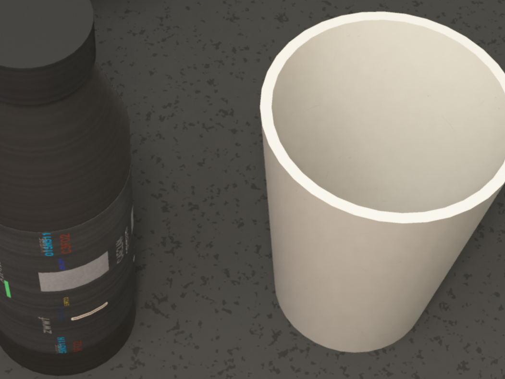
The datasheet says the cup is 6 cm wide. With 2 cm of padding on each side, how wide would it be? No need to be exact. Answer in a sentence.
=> It works out to 10 cm.
